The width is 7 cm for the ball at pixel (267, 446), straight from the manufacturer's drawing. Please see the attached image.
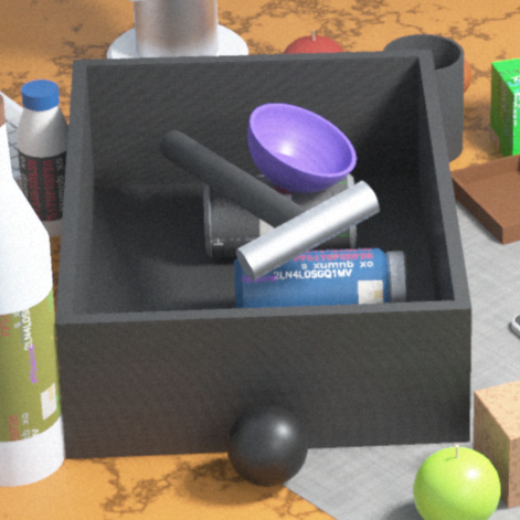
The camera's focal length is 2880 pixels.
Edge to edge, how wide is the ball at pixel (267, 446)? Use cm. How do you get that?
Actual size = 7.0 cm, as given
There's nothing to calculate: the width is 7.0 cm.
